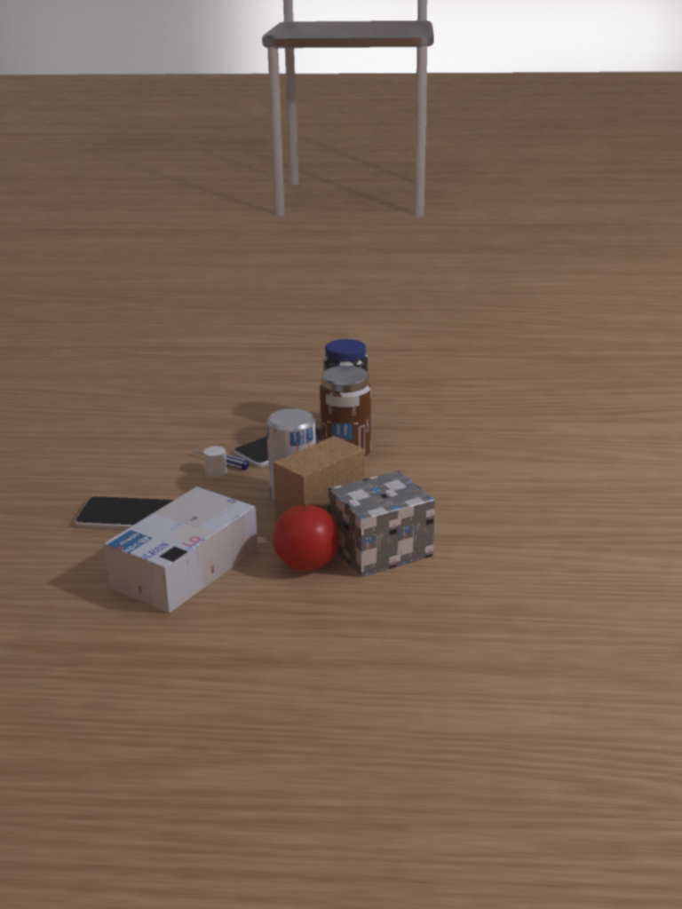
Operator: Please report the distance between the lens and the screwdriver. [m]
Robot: Depth: 1.58 meters.
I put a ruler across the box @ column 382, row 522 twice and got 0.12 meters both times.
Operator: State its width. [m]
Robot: 0.12 meters wide.
